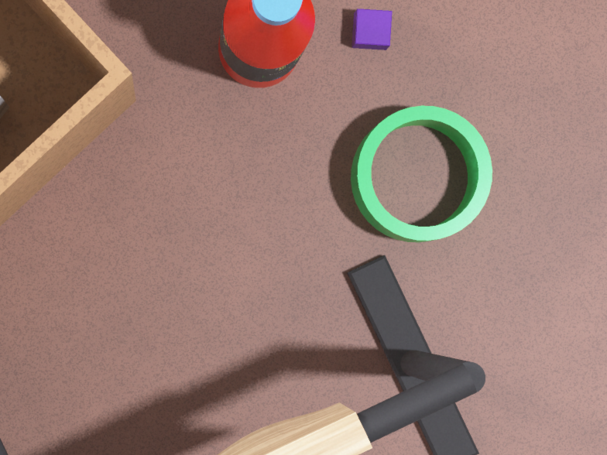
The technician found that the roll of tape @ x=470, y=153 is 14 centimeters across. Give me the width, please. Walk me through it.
Actual span = 14.0 cm (as stated)
So the width is 14.0 cm.
